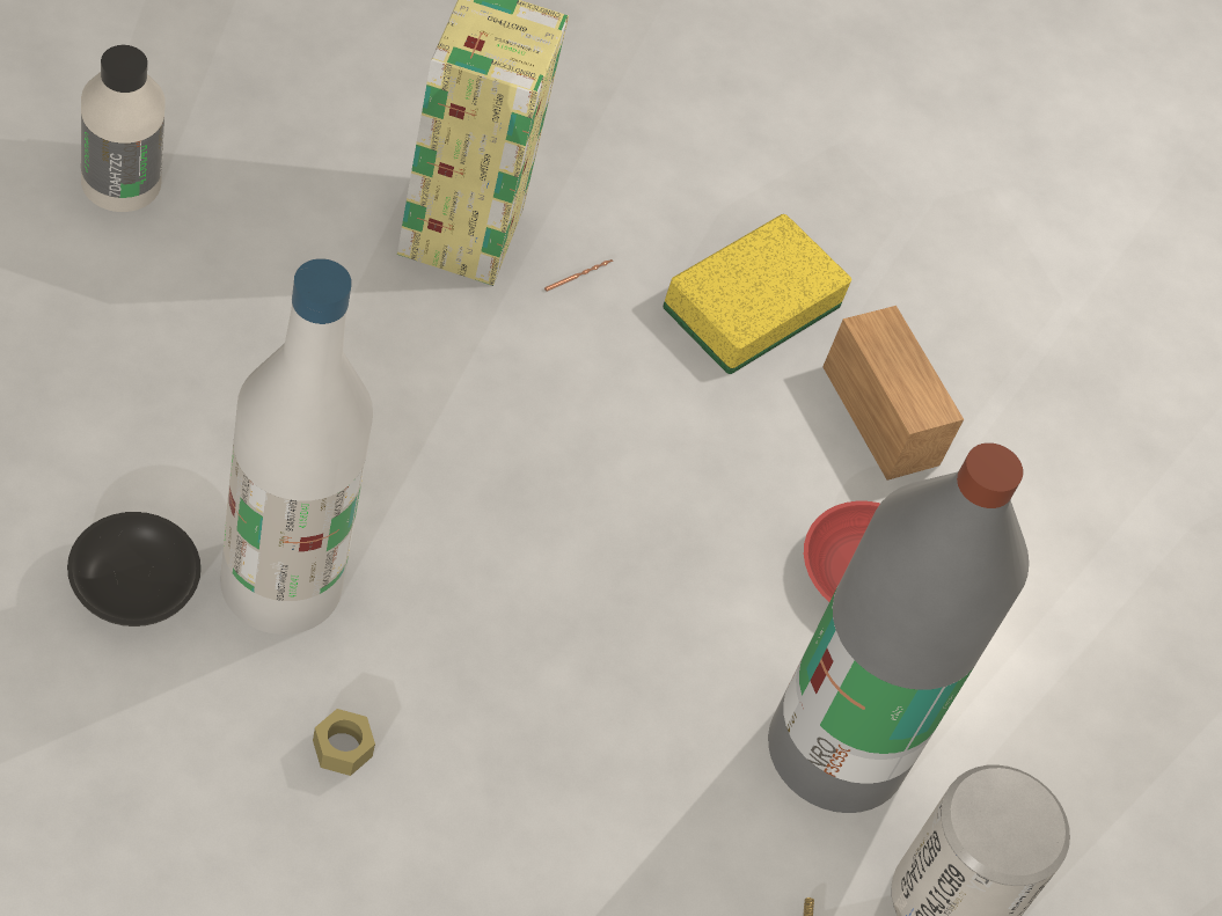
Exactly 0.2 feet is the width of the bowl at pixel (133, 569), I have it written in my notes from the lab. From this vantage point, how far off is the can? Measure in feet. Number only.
3.4
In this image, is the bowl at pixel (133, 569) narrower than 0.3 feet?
Yes.
